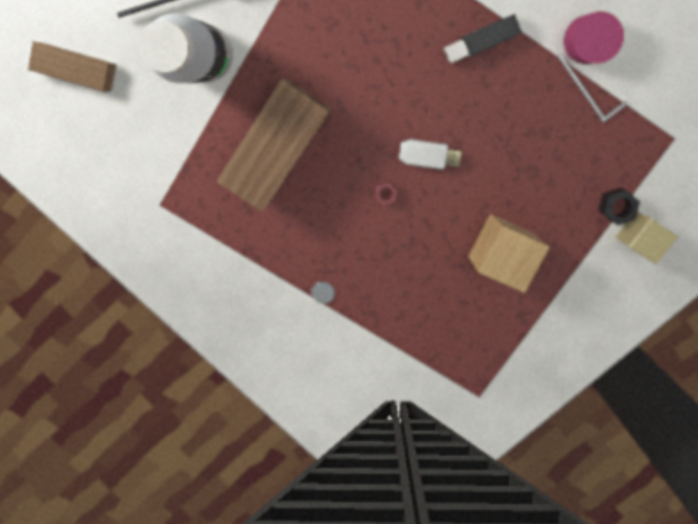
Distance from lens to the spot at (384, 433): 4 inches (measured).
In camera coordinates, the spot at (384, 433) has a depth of 4 inches.
